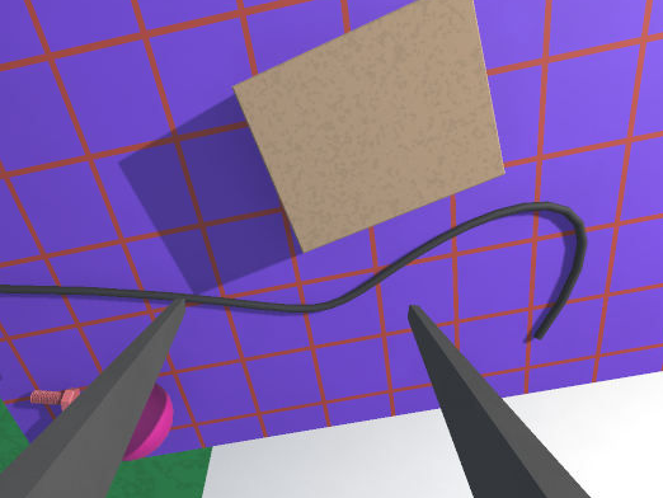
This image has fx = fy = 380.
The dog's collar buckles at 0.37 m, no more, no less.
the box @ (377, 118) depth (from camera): 0.2 m.
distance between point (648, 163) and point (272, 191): 0.24 m.
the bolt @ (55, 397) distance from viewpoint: 0.27 m.
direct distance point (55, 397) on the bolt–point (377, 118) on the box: 0.3 m.
